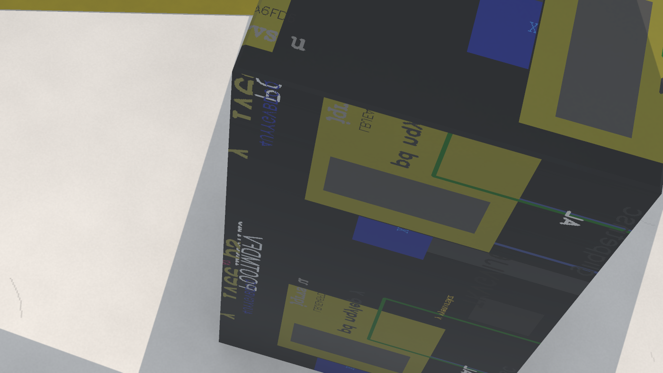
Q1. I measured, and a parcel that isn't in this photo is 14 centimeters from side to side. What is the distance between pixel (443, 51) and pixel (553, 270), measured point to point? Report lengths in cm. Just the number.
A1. 6.5

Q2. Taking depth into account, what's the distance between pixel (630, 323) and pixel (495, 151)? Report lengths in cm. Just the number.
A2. 18.9

